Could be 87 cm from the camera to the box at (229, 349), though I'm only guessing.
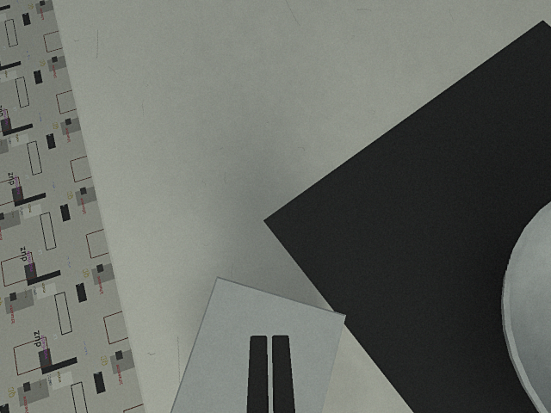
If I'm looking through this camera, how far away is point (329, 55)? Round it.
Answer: approximately 36 cm
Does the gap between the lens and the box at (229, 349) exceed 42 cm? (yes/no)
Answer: no
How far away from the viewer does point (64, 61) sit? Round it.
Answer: approximately 113 cm
